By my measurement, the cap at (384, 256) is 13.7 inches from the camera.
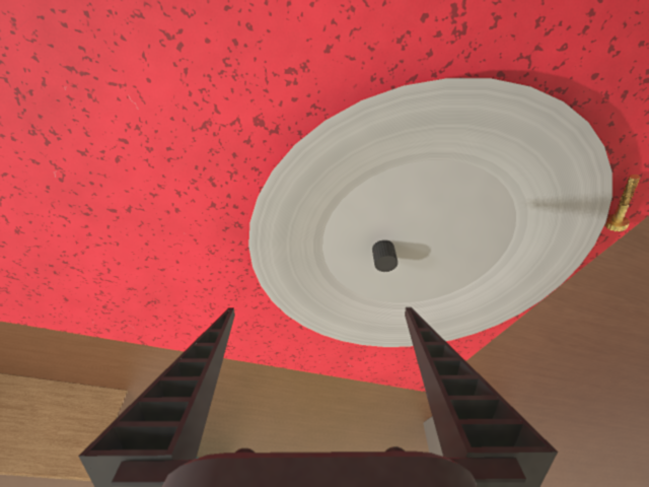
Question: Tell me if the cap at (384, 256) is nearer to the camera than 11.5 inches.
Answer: no

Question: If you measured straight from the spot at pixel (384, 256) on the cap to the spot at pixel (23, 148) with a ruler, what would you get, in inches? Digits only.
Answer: 13

